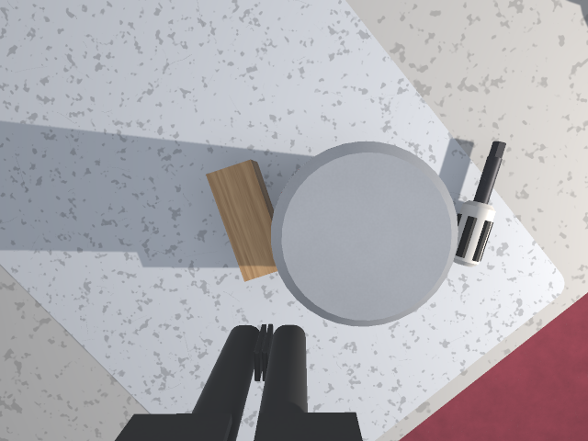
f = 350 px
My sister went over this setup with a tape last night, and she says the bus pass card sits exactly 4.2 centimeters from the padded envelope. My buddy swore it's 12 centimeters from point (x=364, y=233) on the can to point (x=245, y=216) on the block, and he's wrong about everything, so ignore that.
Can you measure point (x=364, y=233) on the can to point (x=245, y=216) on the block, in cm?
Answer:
roughly 10.4 centimeters
